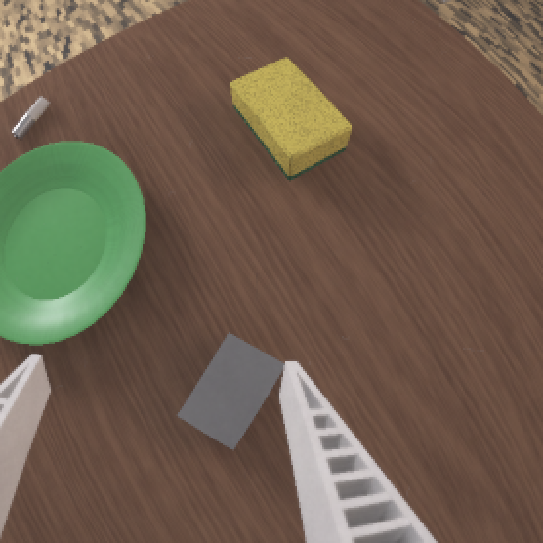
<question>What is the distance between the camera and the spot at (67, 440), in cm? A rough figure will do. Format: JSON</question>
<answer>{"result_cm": 26}</answer>
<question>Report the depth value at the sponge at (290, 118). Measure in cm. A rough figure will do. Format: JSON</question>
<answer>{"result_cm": 29}</answer>
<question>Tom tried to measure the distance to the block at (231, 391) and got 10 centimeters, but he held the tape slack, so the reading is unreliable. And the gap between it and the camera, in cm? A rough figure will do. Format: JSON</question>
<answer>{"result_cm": 25}</answer>
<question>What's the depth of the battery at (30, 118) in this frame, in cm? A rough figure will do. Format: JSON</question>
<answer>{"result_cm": 32}</answer>
